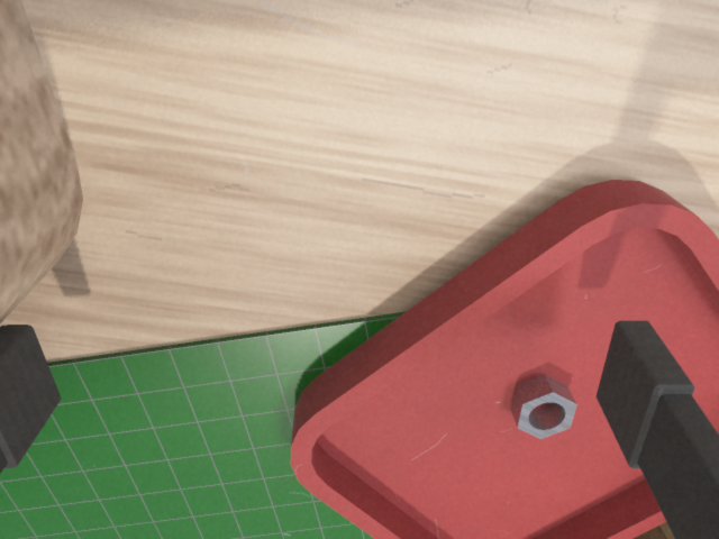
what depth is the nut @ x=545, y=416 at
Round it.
Roughly 14 centimeters from the viewpoint.
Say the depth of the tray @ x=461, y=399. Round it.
I'd say 14 centimeters.
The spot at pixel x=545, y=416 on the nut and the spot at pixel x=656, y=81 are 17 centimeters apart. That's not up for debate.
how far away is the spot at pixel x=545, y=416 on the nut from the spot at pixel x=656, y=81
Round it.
I get 17 centimeters.
